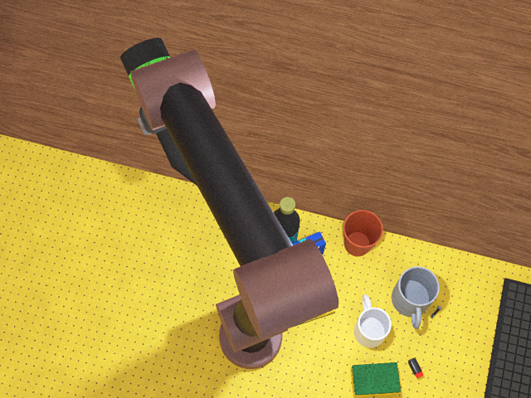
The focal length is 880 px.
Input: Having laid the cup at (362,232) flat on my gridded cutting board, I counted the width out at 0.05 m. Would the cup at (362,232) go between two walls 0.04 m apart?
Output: nope
